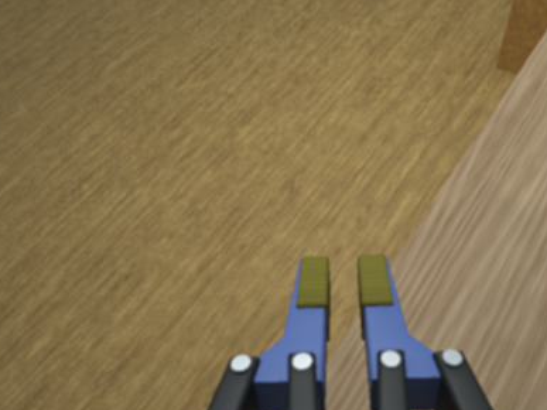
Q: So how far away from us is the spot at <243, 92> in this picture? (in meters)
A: 1.993 m
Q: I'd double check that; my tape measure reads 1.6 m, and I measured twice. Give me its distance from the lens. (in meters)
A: 1.6 m
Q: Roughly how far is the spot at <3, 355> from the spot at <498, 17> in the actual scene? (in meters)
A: 2.052 m
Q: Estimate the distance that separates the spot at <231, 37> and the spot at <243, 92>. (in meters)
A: 0.37 m
